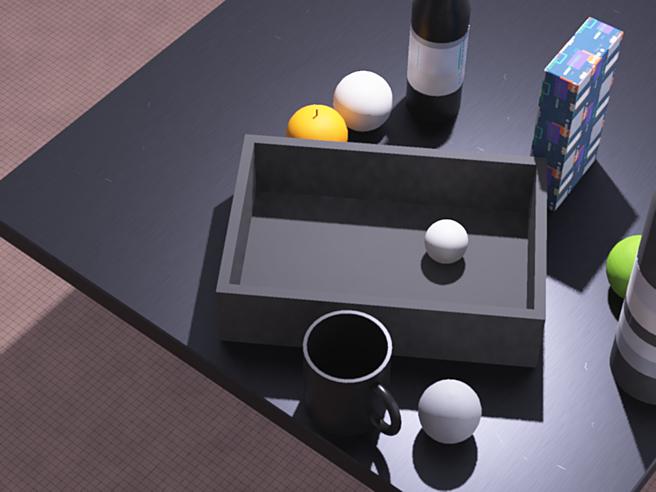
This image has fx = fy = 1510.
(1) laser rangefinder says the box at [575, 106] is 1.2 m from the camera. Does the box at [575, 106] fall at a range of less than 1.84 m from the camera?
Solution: Yes.
